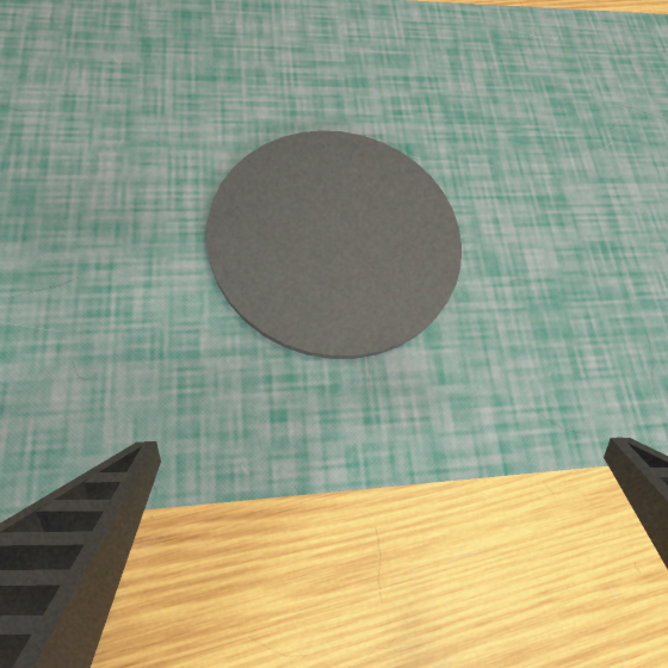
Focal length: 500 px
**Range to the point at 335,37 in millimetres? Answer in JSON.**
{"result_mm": 231}

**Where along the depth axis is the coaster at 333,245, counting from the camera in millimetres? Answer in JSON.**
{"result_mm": 189}

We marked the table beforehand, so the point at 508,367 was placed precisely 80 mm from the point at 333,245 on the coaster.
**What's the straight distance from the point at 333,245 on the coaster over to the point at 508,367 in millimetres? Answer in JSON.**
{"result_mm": 80}

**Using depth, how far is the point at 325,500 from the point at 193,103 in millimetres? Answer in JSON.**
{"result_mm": 168}

